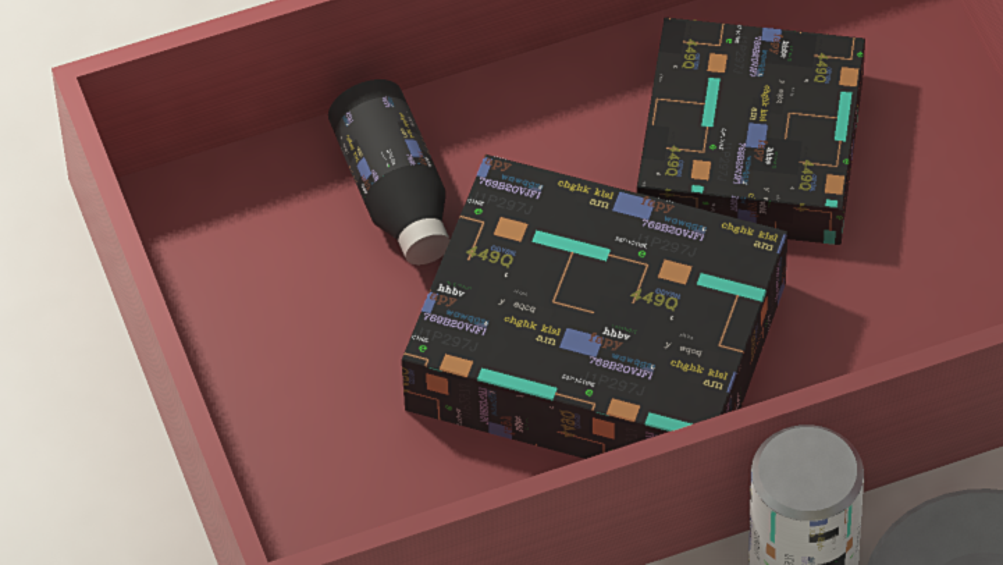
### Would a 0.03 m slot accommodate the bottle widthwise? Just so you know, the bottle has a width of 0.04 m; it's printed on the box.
no

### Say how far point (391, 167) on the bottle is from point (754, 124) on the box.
0.19 m

